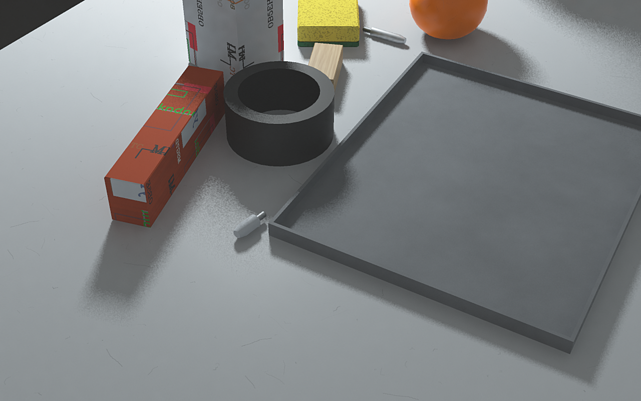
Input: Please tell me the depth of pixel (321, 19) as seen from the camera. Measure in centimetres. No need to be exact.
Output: roughly 99cm
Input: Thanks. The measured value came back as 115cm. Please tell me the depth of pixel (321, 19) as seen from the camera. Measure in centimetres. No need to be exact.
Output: 115cm
